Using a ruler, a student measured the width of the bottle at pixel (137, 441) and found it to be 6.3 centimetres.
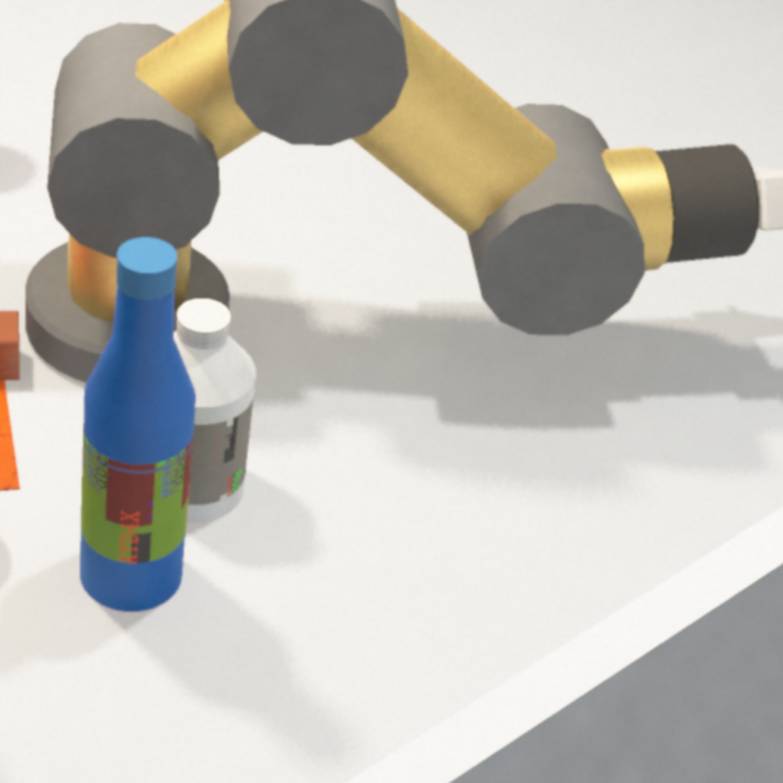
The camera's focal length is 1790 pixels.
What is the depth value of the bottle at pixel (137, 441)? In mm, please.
about 1010mm
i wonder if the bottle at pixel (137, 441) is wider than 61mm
yes
